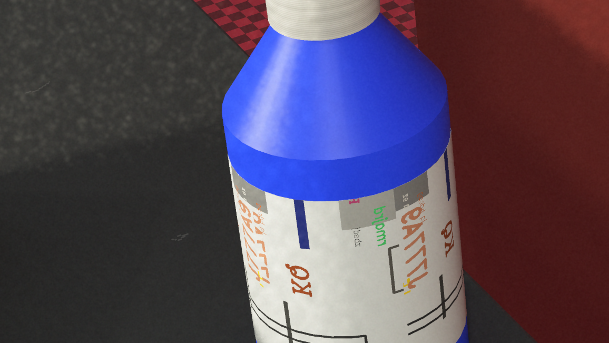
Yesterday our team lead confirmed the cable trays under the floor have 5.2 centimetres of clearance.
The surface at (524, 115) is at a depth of 103.9 centimetres.
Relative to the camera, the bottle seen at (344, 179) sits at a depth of 58.6 centimetres.
